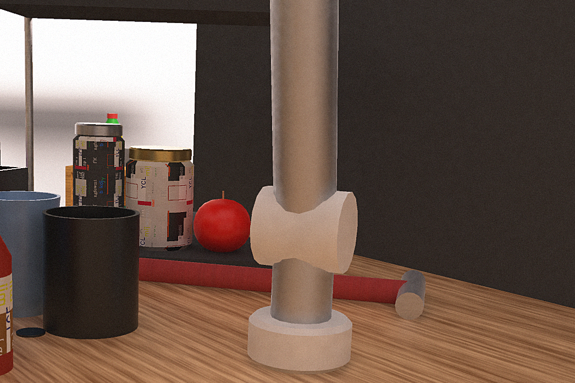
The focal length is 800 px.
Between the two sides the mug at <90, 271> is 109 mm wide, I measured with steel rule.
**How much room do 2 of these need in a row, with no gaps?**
218 mm

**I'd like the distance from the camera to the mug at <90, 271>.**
895 mm

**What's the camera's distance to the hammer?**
1145 mm

